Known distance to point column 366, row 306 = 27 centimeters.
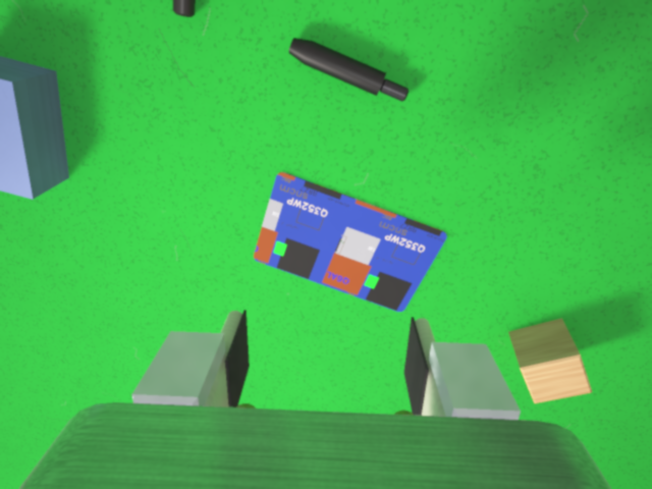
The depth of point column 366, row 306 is 27 centimeters.
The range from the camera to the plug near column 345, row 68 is 18.8 centimeters.
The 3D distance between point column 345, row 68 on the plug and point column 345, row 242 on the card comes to 9.7 centimeters.
